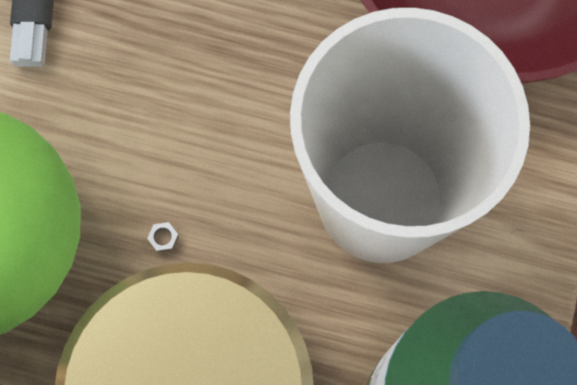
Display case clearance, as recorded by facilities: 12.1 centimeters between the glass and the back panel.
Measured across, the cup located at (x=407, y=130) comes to 6.8 centimeters.
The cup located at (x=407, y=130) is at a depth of 40.4 centimeters.
